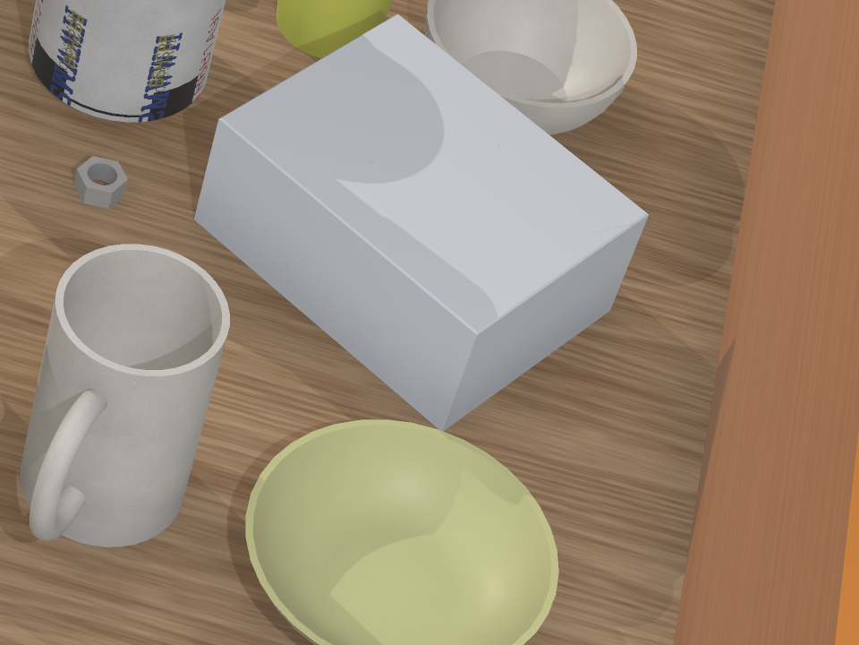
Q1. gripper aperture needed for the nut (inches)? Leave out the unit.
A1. 0.9

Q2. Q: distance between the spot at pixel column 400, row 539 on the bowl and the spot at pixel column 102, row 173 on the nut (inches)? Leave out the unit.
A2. 8.7

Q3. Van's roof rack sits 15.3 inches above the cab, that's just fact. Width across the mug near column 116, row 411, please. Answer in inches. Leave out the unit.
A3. 2.5

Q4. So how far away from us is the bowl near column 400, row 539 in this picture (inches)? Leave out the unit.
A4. 47.7

